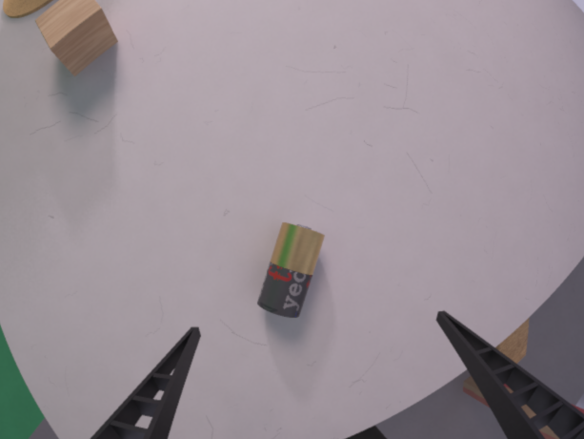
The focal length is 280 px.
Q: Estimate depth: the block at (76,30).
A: 10.6 cm.
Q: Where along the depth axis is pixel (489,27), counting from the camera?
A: 23.9 cm.
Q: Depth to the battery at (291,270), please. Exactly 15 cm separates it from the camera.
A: 15 cm.
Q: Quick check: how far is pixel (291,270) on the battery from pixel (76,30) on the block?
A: 19.4 cm.
